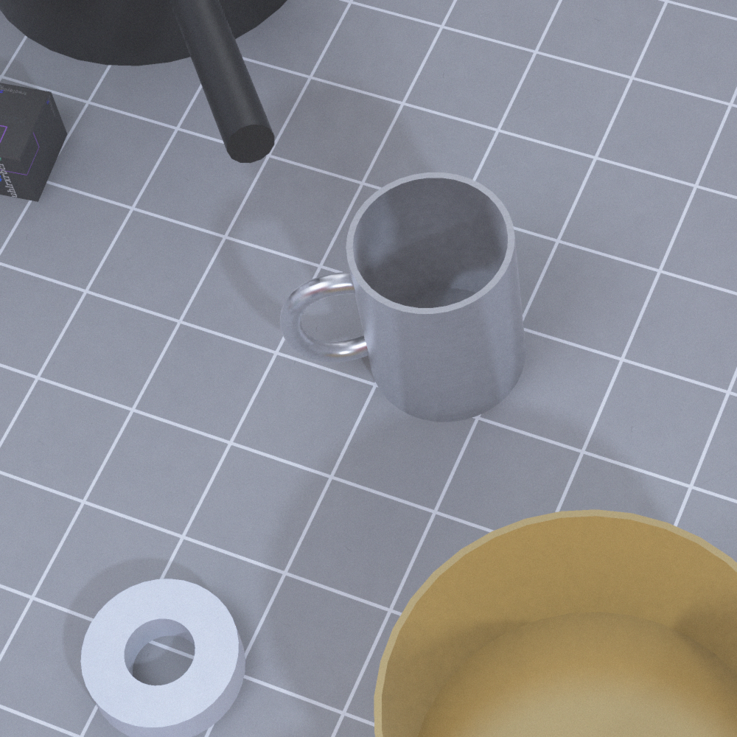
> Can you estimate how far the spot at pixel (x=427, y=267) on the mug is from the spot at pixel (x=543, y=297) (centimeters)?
6 cm
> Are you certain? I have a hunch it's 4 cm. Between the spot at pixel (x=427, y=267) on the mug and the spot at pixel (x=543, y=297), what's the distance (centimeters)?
6 cm
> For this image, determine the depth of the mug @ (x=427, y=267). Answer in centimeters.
107 cm
